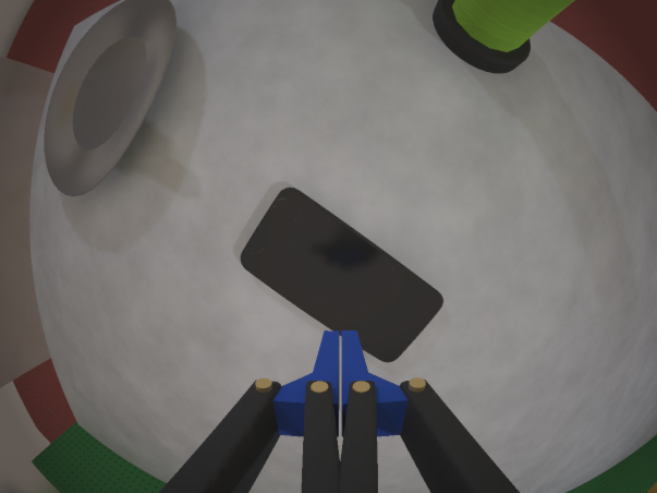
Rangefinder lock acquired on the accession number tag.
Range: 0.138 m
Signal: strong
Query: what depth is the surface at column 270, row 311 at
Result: 0.2 m
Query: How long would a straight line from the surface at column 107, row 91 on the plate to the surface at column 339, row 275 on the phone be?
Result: 0.314 m
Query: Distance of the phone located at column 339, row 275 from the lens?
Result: 0.183 m
